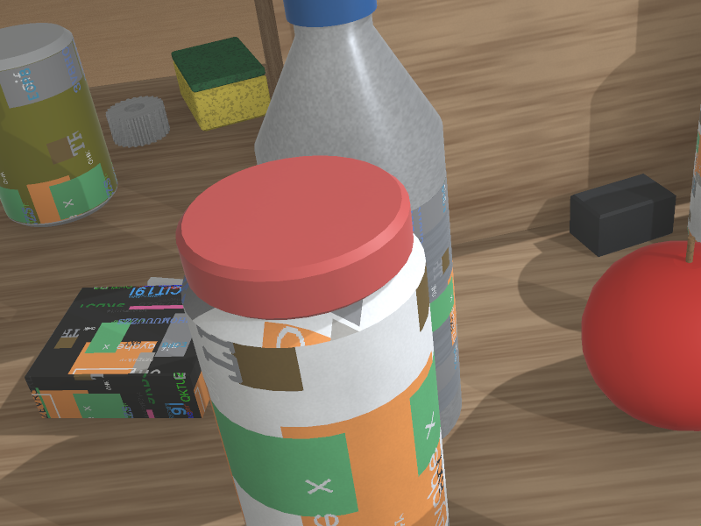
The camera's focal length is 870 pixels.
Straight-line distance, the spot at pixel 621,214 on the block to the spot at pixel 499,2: 12.3 centimeters.
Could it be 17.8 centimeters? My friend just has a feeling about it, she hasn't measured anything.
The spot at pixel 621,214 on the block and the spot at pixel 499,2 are 12.3 centimeters apart.
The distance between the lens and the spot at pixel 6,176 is 53 centimeters.
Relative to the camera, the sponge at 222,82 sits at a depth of 62.9 centimeters.
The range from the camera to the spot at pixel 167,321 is 40.3 centimeters.
